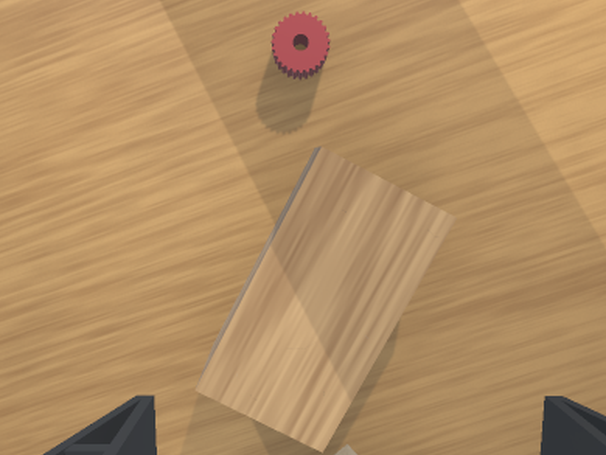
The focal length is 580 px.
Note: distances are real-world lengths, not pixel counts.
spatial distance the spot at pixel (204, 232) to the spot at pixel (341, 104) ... 7.5 cm
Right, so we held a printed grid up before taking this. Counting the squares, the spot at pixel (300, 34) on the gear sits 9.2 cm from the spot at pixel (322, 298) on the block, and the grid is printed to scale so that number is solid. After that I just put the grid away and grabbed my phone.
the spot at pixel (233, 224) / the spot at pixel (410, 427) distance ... 11.3 cm
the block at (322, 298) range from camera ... 18.5 cm
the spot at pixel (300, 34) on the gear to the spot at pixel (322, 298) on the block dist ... 9.2 cm
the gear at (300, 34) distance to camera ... 20.4 cm
